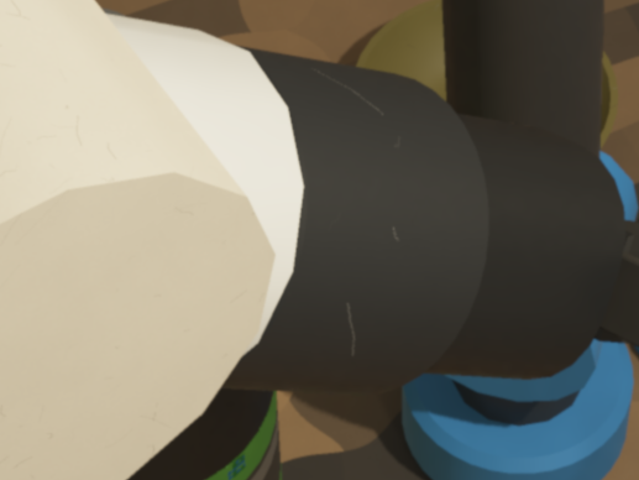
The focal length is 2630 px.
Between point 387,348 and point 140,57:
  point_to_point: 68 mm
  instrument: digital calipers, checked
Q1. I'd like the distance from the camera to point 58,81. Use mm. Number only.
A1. 344

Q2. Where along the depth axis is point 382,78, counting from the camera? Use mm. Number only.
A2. 427

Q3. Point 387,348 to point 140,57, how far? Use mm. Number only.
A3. 68

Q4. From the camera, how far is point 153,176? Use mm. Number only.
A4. 336

